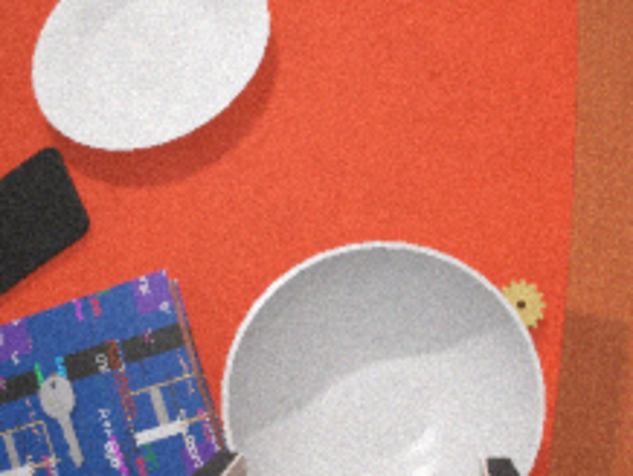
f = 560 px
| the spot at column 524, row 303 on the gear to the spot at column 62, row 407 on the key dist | 29 centimetres |
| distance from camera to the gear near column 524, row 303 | 33.6 centimetres |
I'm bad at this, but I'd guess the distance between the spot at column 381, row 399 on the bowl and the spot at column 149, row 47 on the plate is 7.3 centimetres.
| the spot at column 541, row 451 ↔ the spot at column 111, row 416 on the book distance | 26.5 centimetres |
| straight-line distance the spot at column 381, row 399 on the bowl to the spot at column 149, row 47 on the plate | 29.7 centimetres |
